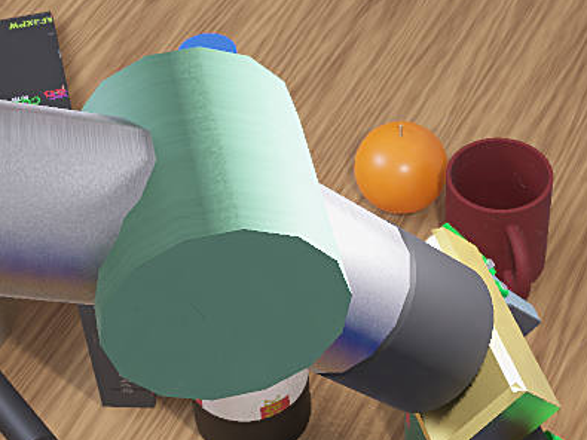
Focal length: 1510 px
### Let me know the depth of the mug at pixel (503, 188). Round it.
About 1.06 metres.

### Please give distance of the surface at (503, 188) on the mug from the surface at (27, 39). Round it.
About 0.42 metres.

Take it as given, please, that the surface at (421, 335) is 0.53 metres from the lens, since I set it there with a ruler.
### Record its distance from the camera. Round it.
0.53 metres.

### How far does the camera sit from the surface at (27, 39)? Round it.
About 1.23 metres.

